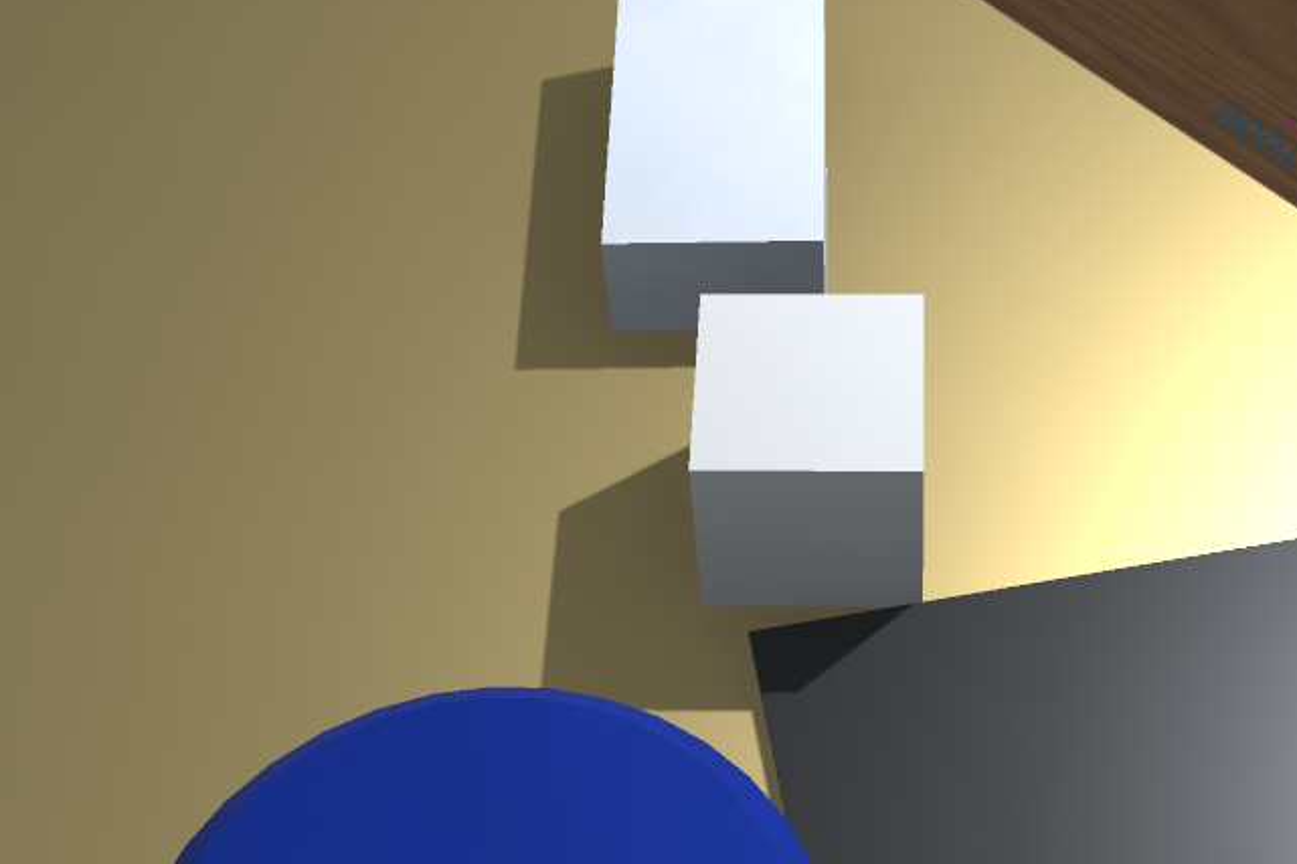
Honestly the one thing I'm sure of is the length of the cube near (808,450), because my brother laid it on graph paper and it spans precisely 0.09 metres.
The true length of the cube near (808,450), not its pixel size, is 0.09 metres.
